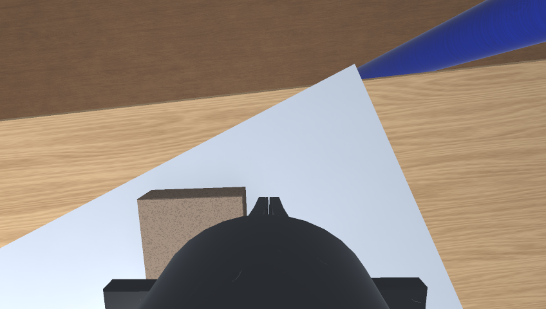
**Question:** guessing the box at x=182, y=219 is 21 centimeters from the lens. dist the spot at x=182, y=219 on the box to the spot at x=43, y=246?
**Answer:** 17.5 centimeters

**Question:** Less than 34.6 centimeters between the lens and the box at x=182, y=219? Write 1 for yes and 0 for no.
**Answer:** 1

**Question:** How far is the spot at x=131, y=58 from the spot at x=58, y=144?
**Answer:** 101.7 centimeters

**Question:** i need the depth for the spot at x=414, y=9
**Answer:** 111.1 centimeters

